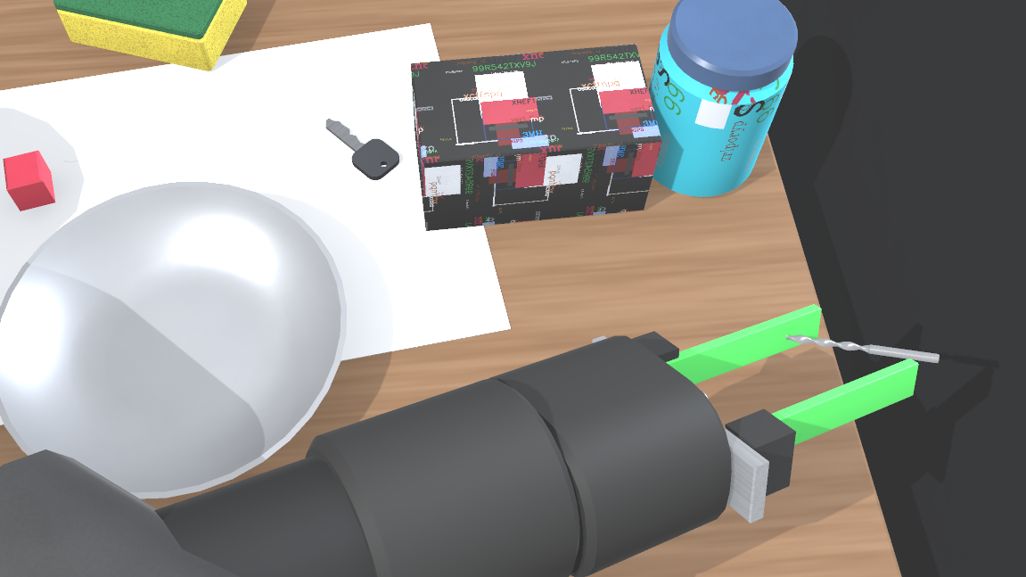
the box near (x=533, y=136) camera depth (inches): 21
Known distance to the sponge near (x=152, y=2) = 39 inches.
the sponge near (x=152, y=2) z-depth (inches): 39
